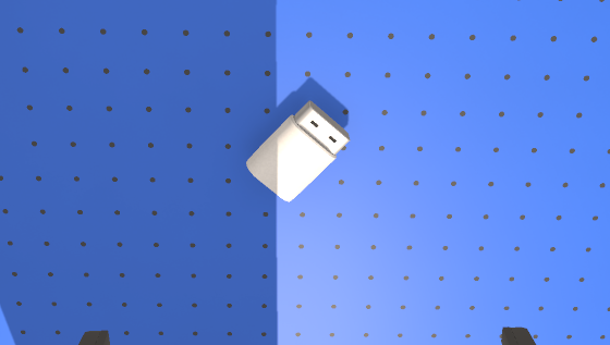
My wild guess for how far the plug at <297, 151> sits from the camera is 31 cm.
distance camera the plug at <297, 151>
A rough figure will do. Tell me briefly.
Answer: Maybe 25 cm.
